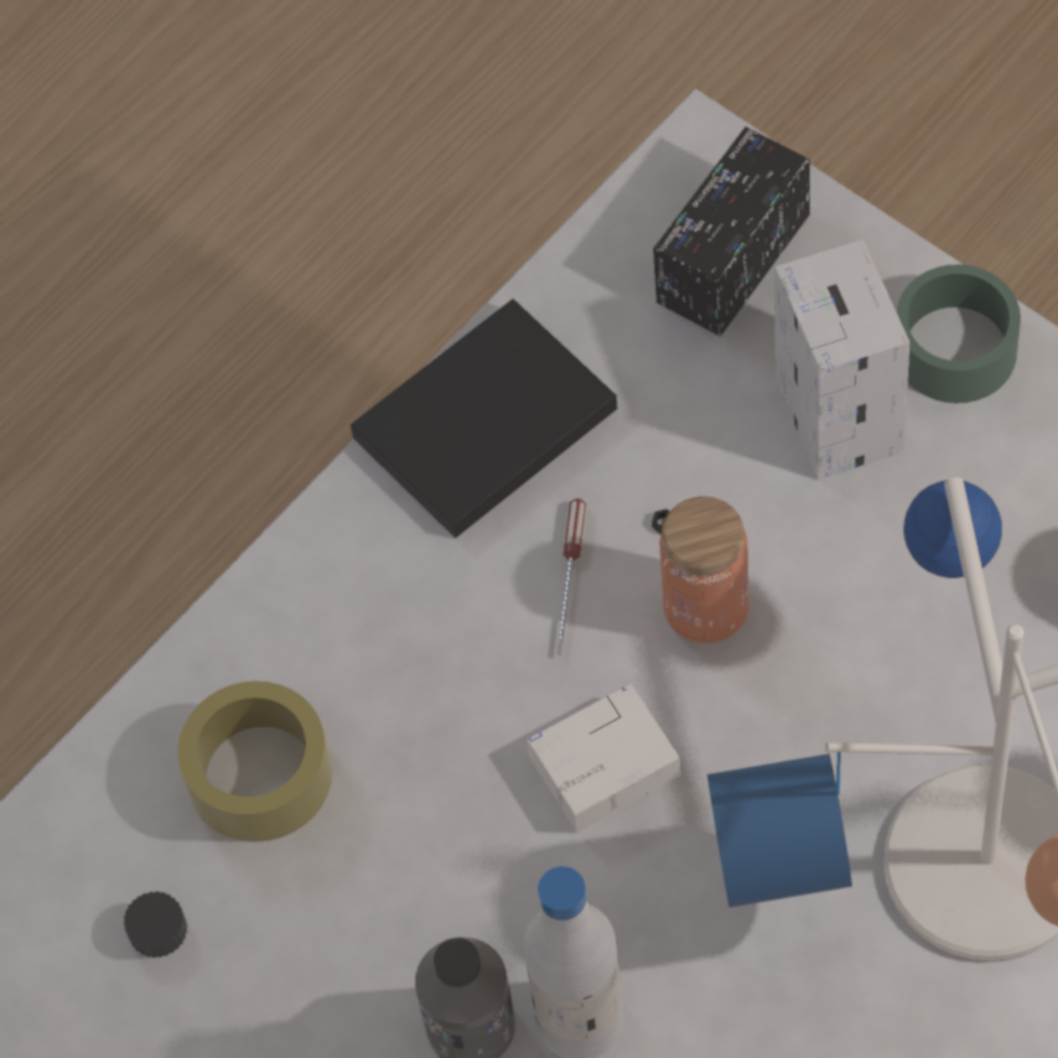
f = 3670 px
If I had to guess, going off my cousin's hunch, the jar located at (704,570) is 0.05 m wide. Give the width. Approximately 0.06 m.
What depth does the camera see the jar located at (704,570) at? Approximately 2.54 m.
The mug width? Approximately 0.08 m.
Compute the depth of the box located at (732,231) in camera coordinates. Approximately 2.72 m.
